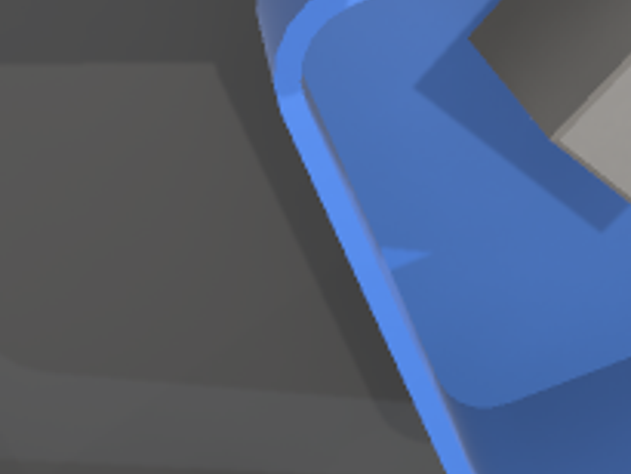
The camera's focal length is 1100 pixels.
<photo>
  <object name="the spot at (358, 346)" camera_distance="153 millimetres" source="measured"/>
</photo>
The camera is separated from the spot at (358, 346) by 153 millimetres.
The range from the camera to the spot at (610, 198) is 143 millimetres.
